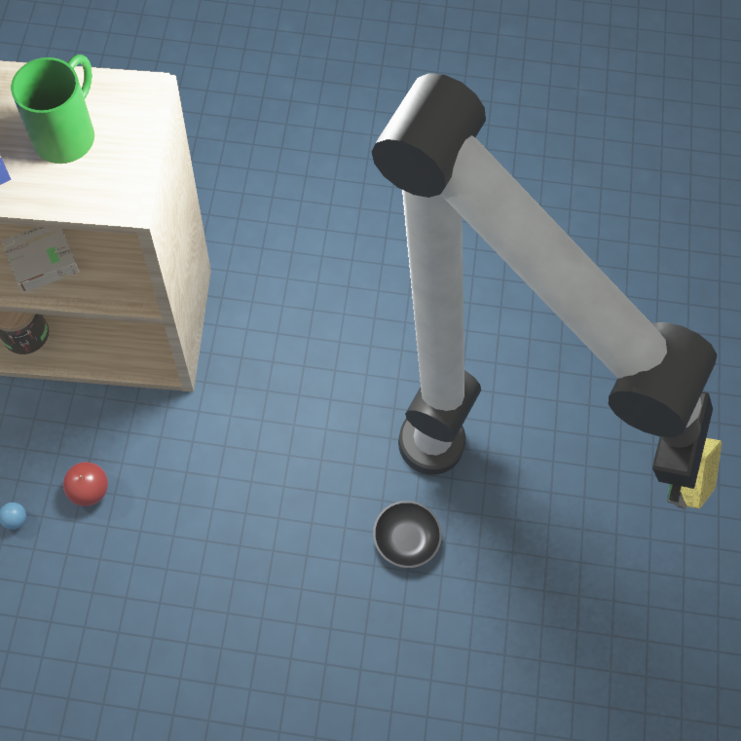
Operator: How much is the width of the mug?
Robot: 0.08 m
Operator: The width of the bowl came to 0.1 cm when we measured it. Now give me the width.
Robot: About 0.1 m, going by the photo. Is 0.1 cm a typo?
